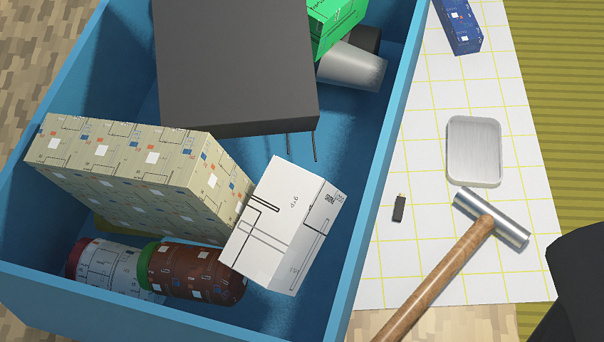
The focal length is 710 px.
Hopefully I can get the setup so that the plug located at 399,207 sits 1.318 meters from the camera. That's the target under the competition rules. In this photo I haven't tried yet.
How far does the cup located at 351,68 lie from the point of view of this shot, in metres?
roughly 0.98 m
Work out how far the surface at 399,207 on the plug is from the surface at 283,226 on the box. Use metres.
roughly 0.295 m
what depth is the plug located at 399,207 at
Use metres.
roughly 0.984 m
